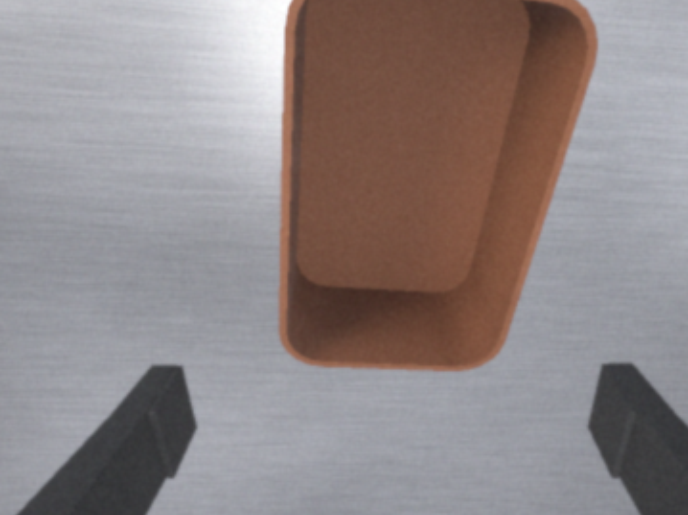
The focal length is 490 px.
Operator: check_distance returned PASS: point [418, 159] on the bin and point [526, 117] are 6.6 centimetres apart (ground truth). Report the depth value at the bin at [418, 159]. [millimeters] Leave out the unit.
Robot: 288
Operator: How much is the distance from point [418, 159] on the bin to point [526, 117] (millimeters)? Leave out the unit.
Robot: 66
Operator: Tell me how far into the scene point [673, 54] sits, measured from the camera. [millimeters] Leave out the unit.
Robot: 257
